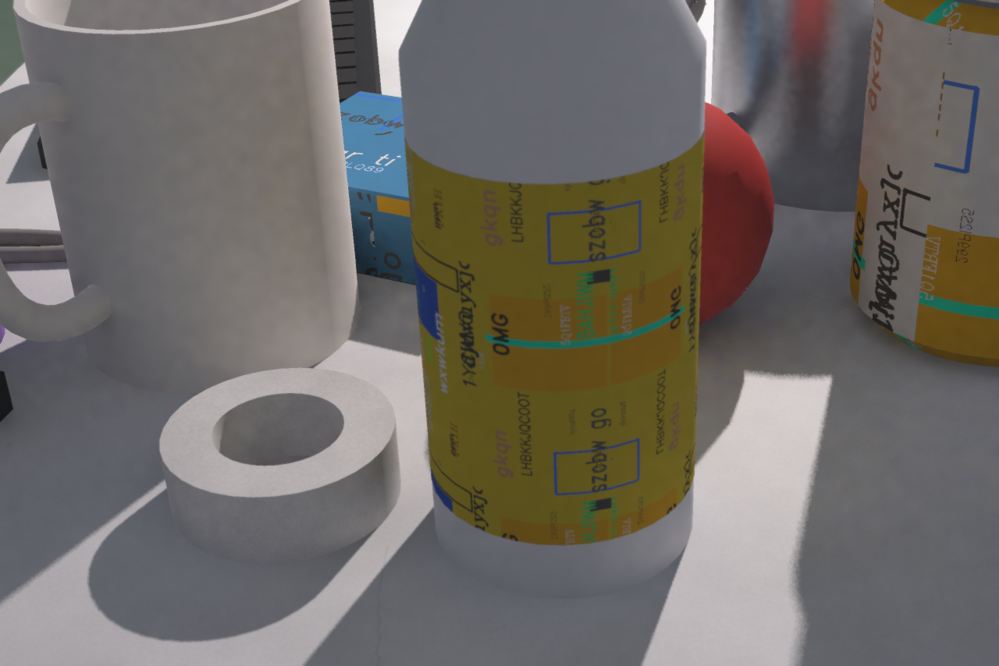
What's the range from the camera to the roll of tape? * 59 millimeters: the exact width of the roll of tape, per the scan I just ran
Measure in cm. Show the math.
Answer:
True span ≈ 5.9 cm (given)
Edges: (166, 483), (397, 448)
Span in the image = √((397 - 166)² + (483 - 448)²) = 234 px
Focal length ≈ 1440 px
Distance from the camera = focal length · true span / span in the image = 1440 · 5.9 / 234 = 36.3 cm
